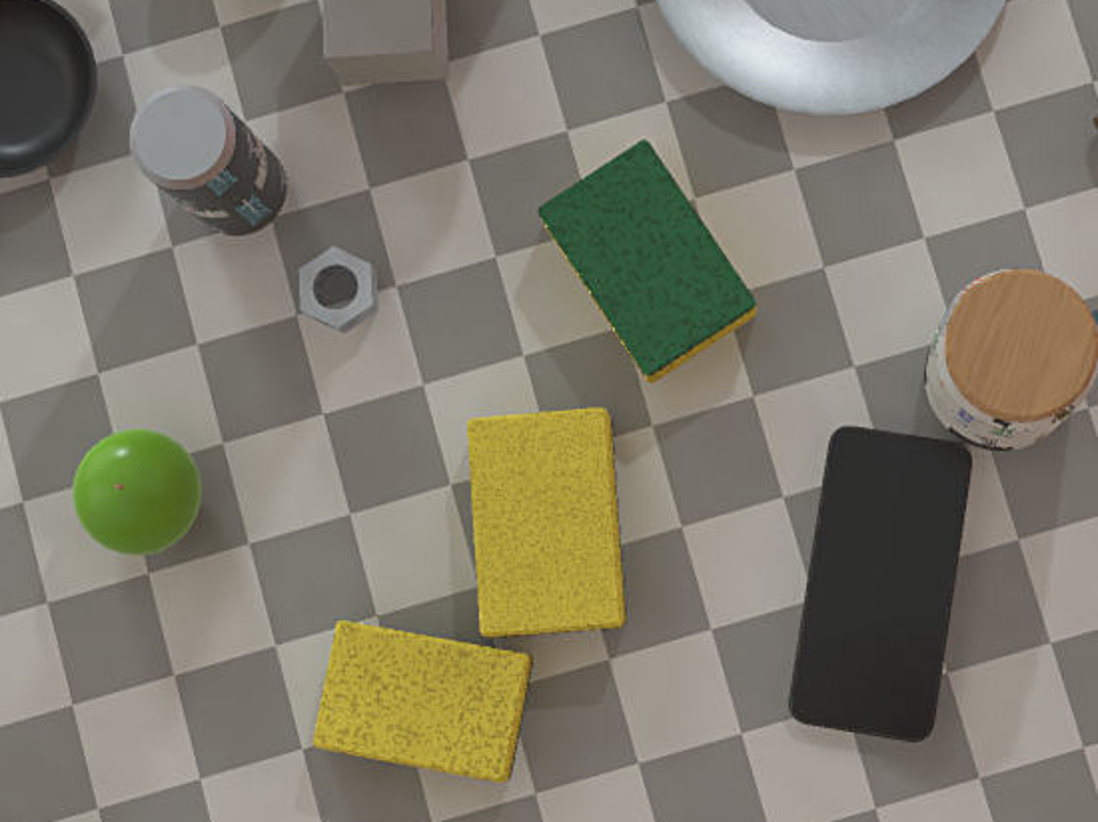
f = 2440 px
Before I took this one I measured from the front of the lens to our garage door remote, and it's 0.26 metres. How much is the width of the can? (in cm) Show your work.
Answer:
Depth ≈ 120.5 cm
Edges: (173, 197), (245, 125)
Span in the image = √((245 - 173)² + (197 - 125)²) = 102 px
Real span = depth · span in the image / focal length = 120.5 · 102 / 2440 = 5.0 cm
